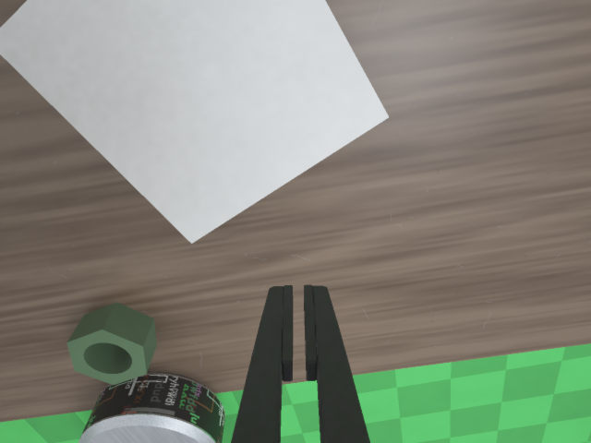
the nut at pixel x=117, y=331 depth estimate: 7.6 inches
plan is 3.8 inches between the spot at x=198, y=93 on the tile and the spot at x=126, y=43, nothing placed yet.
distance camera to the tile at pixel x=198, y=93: 5.8 inches
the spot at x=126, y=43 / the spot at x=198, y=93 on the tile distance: 1.2 inches
